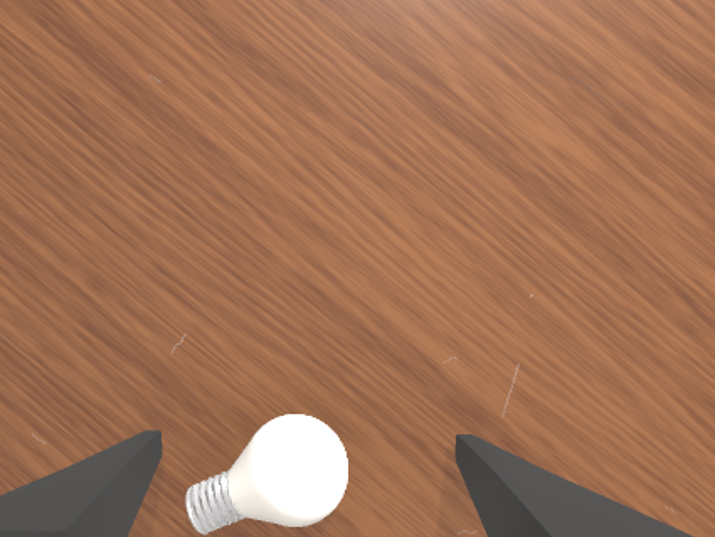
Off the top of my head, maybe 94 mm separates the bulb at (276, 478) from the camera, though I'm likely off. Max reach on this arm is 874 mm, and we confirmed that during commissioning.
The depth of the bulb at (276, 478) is 141 mm.
